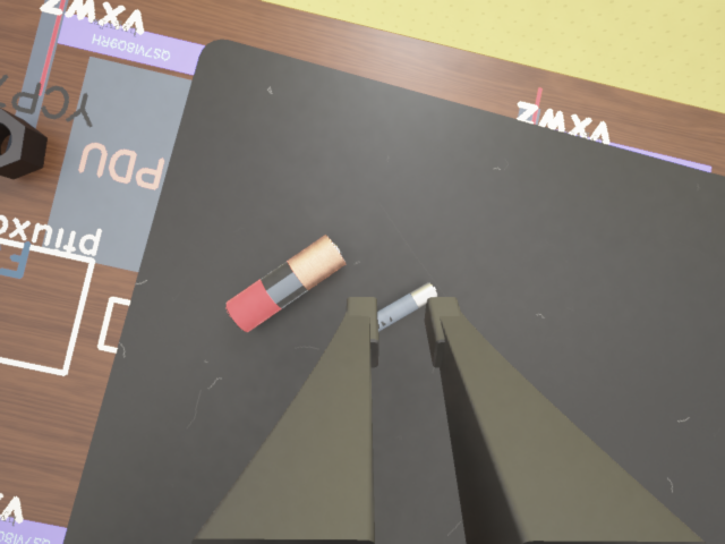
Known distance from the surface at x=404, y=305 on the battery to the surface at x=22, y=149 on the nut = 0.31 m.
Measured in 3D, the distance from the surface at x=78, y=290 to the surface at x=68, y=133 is 0.13 m.
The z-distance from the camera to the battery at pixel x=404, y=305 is 0.31 m.
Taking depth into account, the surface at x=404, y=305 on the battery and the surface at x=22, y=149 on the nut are 0.31 m apart.
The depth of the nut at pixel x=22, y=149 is 0.29 m.
